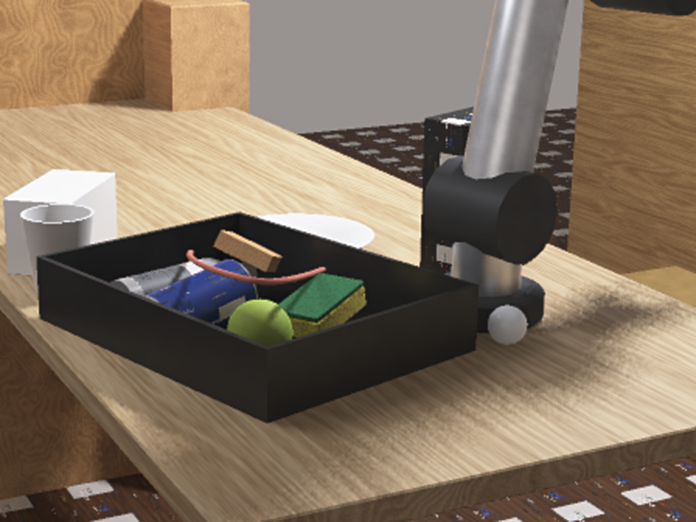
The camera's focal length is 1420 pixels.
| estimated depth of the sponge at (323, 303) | 1.52 metres. |
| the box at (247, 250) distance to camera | 1.64 metres. |
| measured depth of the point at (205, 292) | 1.5 metres. |
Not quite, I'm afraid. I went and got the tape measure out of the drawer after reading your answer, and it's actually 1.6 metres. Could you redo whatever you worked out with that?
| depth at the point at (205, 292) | 1.6 metres. |
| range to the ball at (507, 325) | 1.64 metres. |
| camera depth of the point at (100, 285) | 1.6 metres. |
